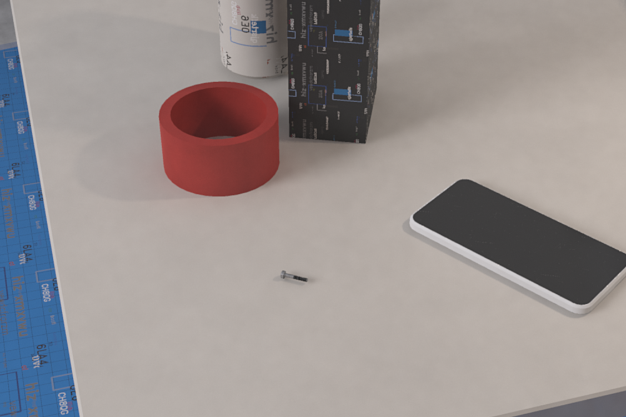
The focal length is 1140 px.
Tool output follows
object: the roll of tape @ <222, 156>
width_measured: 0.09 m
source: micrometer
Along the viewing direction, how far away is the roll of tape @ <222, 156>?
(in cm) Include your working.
True size ≈ 9.0 cm, as given
Edges: (161, 141), (278, 136)
Apparent size = √((278 − 161)² + (141 − 136)²) = 117 px
Distance from the camera = focal length × true size / apparent size = 1140 × 9.0 / 117 = 87.7 cm
